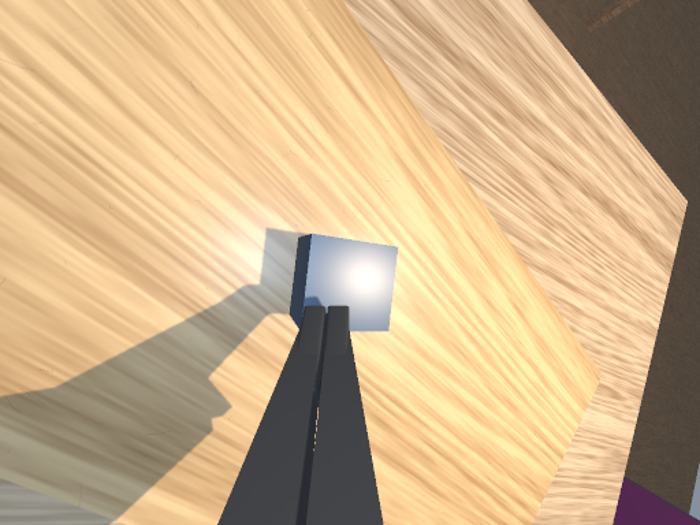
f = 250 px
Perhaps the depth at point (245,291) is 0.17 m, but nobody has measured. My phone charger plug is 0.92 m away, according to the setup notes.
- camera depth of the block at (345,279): 0.111 m
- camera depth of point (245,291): 0.124 m
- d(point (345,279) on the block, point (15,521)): 0.158 m
